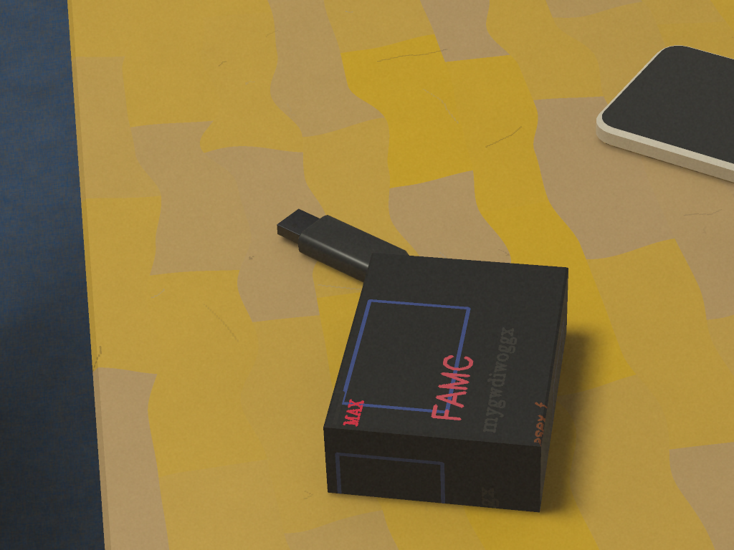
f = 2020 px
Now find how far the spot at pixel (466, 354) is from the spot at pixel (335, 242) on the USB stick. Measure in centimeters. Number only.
9.7
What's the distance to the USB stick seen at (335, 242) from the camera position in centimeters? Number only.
70
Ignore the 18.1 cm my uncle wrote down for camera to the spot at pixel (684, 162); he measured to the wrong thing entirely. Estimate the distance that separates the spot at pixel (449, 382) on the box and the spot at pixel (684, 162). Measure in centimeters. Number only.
17.5
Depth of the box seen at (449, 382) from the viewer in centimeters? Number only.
61
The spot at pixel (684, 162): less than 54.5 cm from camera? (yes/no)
no
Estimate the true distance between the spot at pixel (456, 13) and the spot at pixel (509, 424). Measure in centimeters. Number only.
28.6
